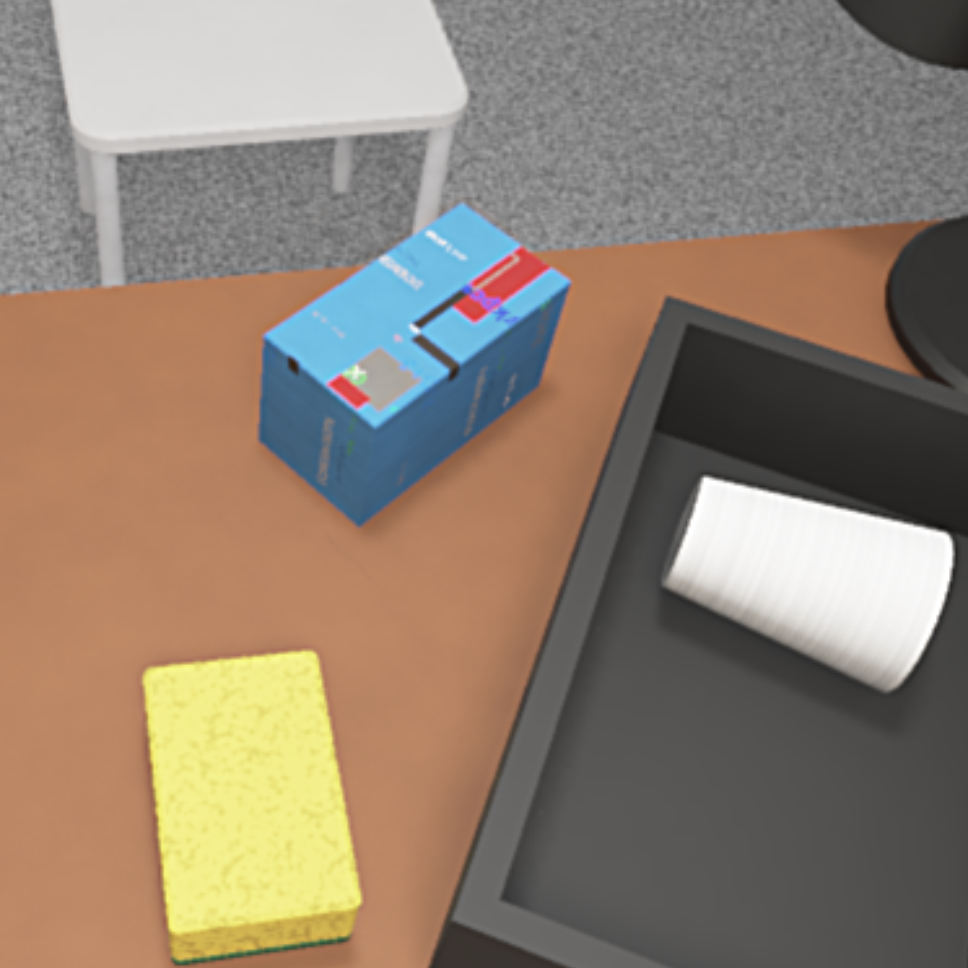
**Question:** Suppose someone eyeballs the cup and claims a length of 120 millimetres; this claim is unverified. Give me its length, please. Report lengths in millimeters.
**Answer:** 101 millimetres

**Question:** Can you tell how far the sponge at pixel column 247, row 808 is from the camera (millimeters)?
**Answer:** 483 millimetres

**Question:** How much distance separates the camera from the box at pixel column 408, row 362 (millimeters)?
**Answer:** 565 millimetres

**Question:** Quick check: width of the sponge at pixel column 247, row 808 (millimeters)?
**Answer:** 65 millimetres

